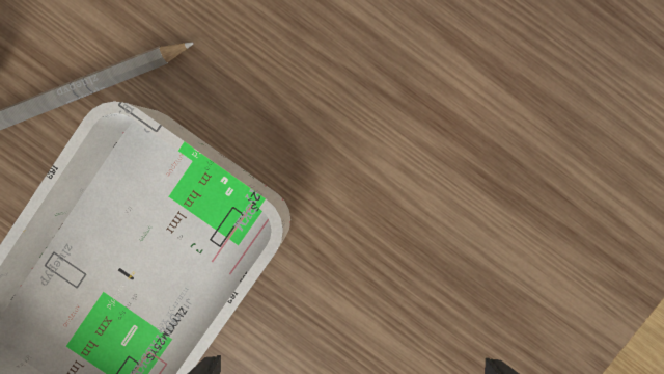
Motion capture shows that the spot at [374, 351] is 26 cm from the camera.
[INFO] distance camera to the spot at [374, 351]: 26 cm
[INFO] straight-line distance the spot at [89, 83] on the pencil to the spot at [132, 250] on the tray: 9.5 cm
